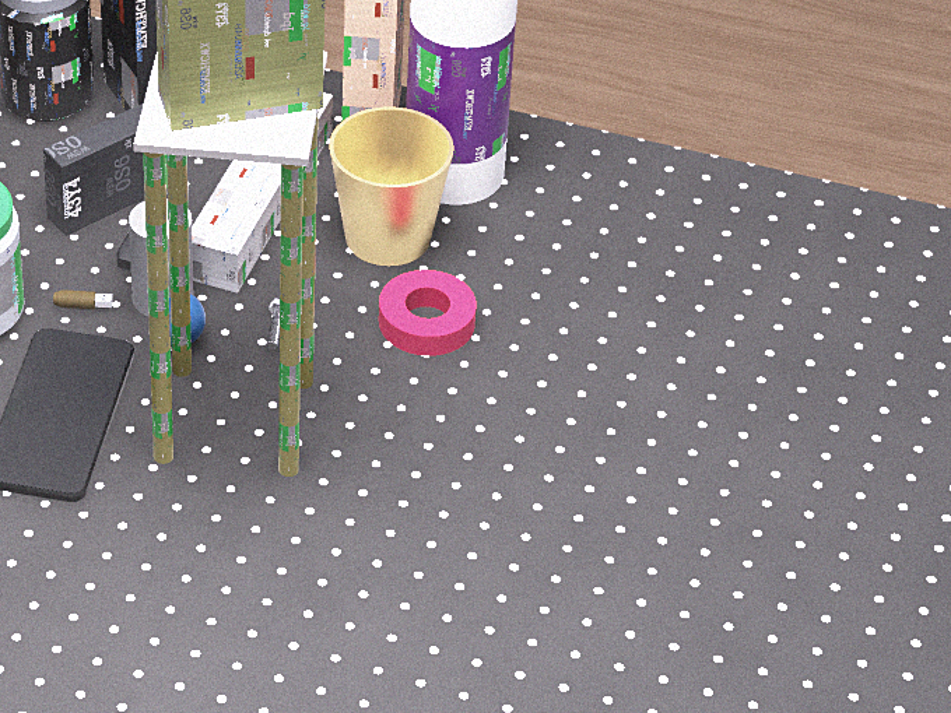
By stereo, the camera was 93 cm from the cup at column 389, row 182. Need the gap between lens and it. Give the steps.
Distance = 93.0 cm (from the question)
Answer: 93.0 cm
